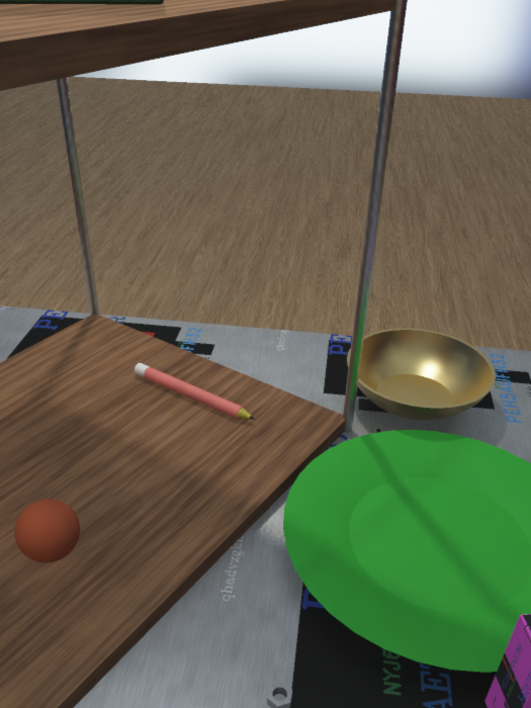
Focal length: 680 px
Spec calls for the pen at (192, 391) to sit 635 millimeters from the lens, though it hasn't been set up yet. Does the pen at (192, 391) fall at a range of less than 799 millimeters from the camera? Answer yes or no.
yes

